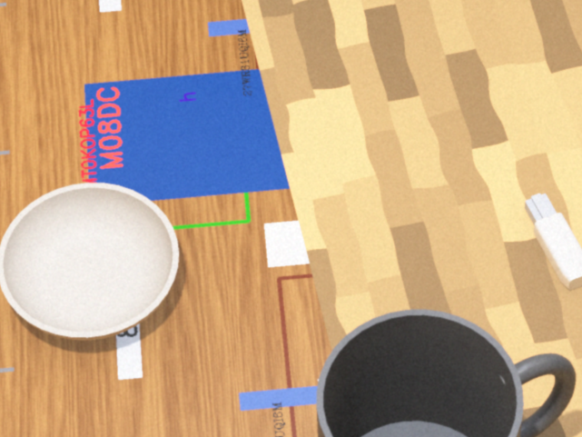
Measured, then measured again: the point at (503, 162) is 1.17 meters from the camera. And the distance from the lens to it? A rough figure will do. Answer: The depth is 1.17 meters.
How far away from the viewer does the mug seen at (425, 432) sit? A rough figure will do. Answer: 1.08 meters.
